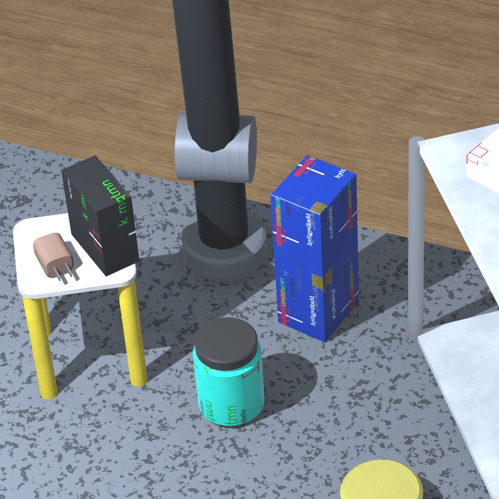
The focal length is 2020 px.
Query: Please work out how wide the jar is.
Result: Around 0.07 m, I'd say.
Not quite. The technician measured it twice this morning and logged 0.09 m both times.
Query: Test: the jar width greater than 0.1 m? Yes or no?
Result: no
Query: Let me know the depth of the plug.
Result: 2.68 m.
